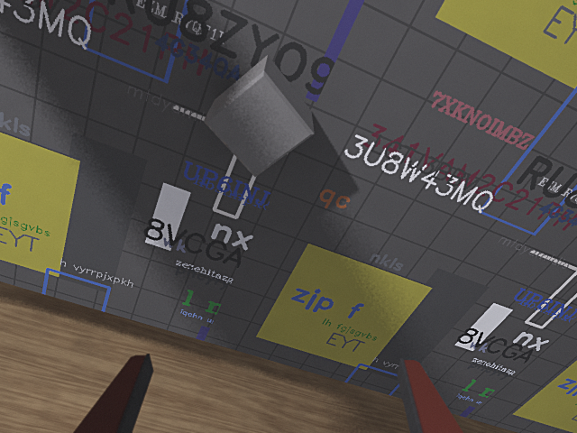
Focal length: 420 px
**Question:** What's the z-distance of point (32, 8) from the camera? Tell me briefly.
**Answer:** About 7.9 inches from the camera.

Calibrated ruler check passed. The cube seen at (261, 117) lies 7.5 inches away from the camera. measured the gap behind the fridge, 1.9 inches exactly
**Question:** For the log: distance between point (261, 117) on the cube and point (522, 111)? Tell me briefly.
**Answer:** It comes to 5.6 inches.

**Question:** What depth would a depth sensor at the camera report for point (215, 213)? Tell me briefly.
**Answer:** It's 10.2 inches away.

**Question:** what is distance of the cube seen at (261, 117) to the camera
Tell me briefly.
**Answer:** It's 7.5 inches away.

